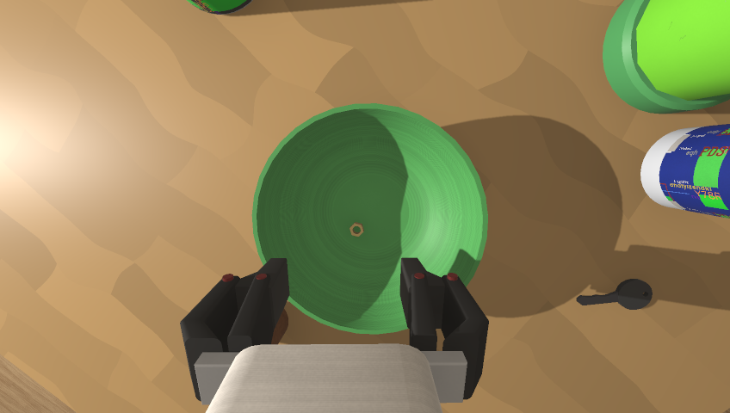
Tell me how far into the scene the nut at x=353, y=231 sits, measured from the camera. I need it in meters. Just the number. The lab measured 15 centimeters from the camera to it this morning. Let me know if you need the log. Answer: 0.15
